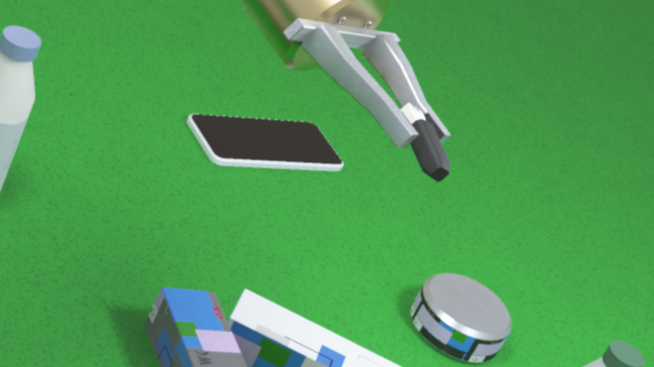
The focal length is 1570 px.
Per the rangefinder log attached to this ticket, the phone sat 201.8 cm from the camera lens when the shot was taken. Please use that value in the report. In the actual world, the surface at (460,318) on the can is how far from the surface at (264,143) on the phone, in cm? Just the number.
37.6

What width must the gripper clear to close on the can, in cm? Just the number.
11.1

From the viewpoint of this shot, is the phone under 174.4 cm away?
No.

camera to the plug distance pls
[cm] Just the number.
110.8

